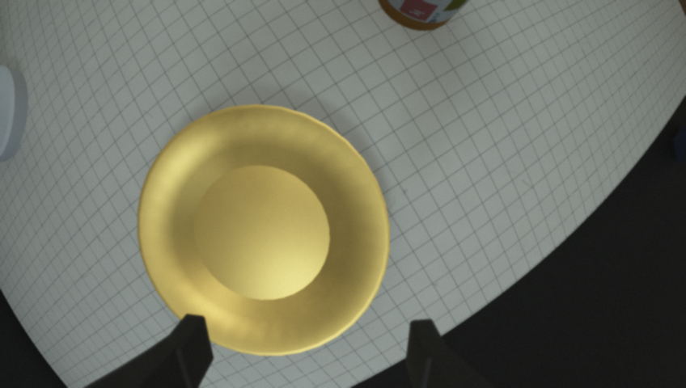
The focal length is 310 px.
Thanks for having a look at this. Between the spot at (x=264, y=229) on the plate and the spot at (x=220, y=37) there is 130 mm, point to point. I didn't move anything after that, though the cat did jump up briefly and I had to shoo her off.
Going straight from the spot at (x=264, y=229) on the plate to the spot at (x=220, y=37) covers 130 mm.
